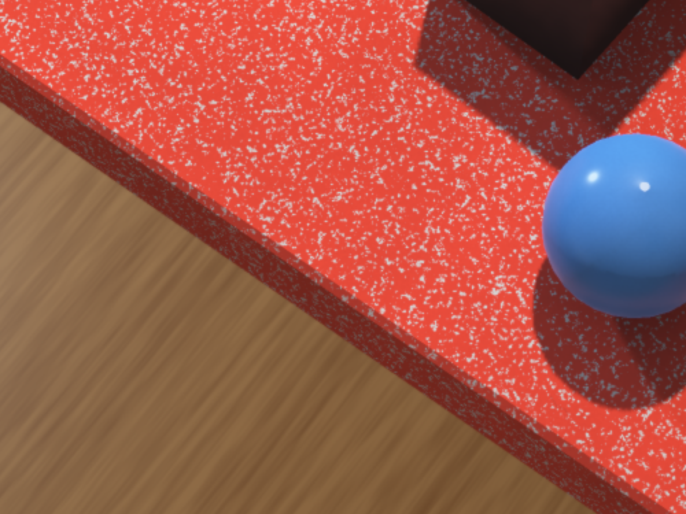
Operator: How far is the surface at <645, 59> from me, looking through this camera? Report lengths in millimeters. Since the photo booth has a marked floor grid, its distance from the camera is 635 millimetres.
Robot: 635 millimetres
